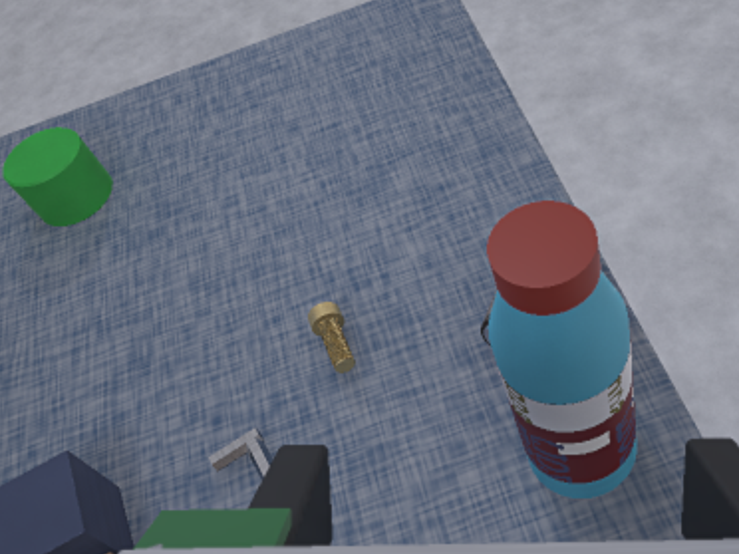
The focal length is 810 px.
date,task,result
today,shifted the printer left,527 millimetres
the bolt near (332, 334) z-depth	367 millimetres.
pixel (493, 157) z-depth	421 millimetres.
